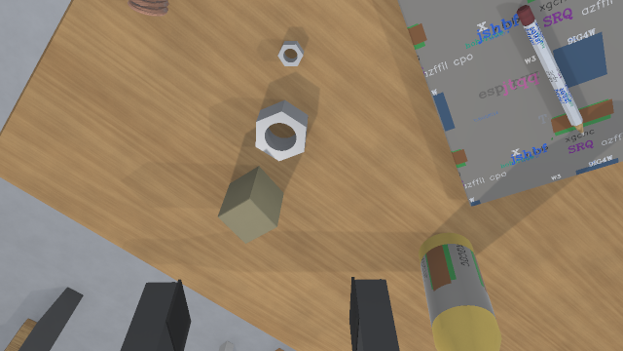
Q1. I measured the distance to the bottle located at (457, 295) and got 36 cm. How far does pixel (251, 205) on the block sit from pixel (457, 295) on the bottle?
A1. It comes to 17.6 cm.

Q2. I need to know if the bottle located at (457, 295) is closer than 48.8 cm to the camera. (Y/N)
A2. Y

